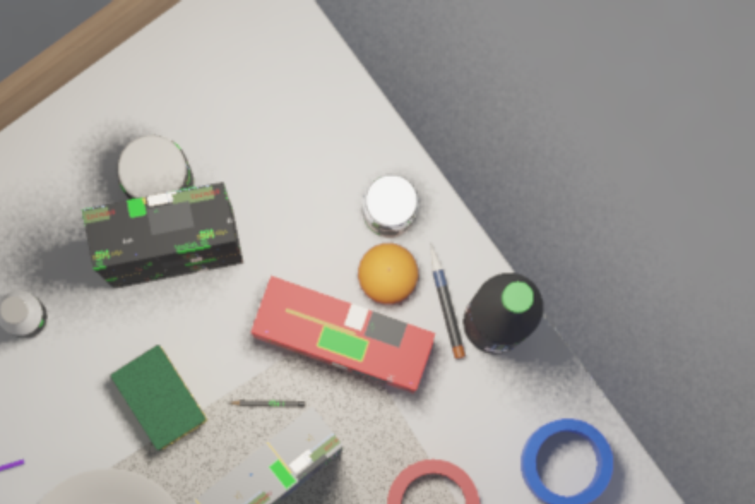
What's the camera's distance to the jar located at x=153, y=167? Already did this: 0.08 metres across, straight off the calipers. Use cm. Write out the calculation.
True span = 8.0 cm, as given
Edge pixels: (116, 171), (185, 158)
Span in pixels = √((185 - 116)² + (171 - 158)²) = 70 px
Focal length ≈ 2040 px
Distance from the camera = focal length × true span / span in pixels = 2040 × 8.0 / 70 = 233.1 cm
